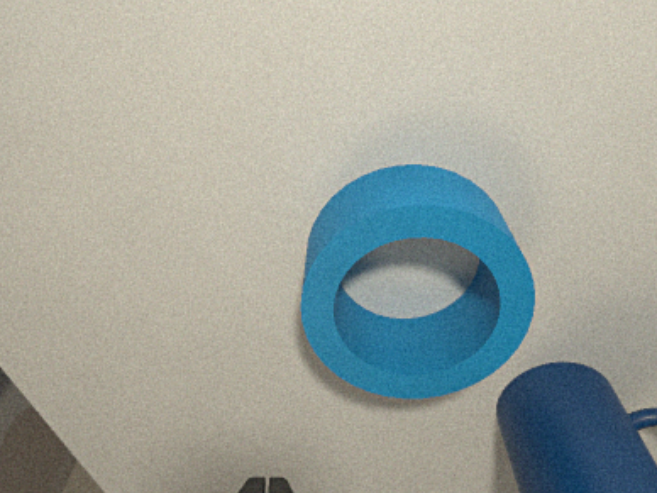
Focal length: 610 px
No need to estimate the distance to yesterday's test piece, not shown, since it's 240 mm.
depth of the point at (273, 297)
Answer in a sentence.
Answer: The point at (273, 297) sits 336 mm from the camera.
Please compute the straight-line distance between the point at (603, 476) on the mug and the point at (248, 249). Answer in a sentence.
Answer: Taking depth into account, the point at (603, 476) on the mug and the point at (248, 249) are 202 mm apart.
